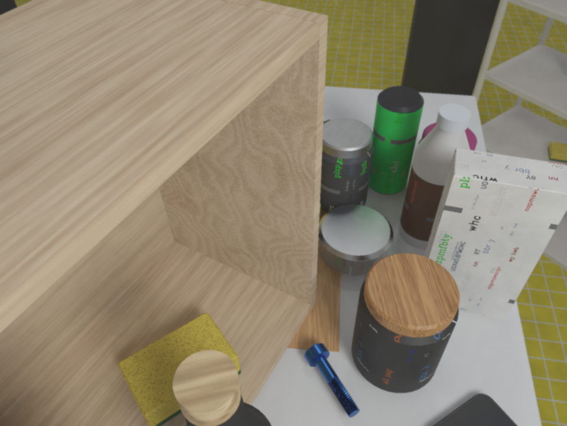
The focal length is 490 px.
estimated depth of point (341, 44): 253 cm
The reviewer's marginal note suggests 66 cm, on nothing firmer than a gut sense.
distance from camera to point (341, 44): 253 cm
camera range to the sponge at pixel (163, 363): 43 cm
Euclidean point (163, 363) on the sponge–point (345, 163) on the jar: 28 cm
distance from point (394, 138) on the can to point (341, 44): 212 cm
